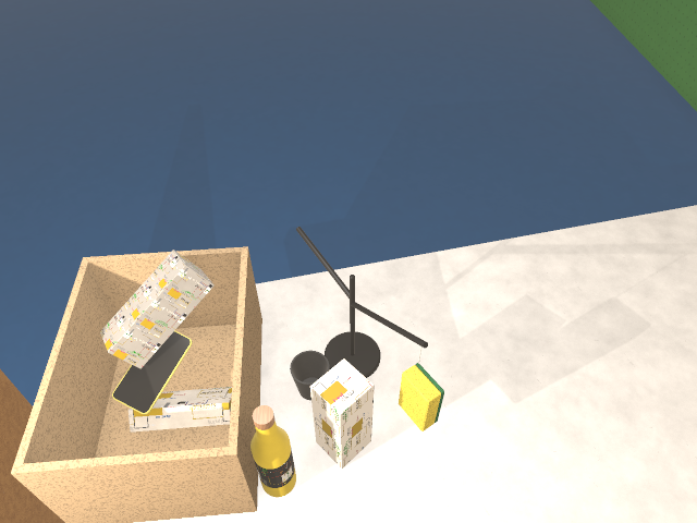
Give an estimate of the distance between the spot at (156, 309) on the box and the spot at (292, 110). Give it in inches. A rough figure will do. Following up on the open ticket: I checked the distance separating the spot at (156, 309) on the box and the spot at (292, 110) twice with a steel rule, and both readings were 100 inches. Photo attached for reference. 100
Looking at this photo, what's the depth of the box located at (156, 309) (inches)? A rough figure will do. 38
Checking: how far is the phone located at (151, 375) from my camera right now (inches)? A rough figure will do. 40
